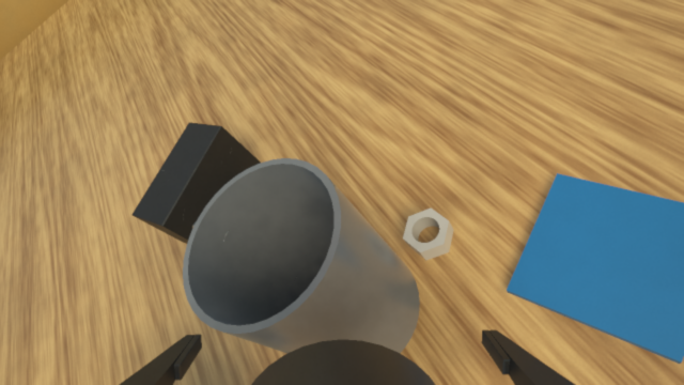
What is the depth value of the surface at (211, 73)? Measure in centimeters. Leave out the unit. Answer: 47.4
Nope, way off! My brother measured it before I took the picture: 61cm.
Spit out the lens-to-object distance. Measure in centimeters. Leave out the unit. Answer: 61
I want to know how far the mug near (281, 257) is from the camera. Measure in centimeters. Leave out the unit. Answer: 31.7
